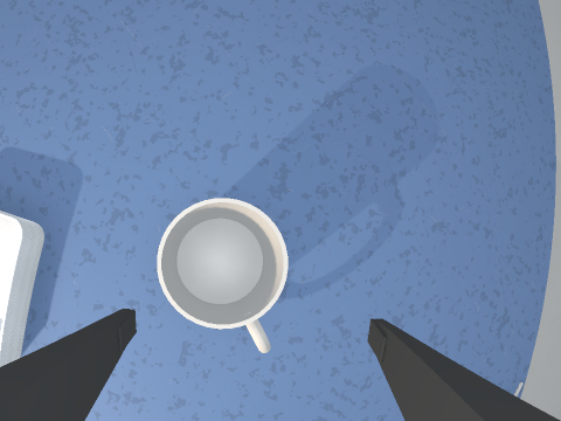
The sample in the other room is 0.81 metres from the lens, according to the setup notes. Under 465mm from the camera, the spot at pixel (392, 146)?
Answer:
yes
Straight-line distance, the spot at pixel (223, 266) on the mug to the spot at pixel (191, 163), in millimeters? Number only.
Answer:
105
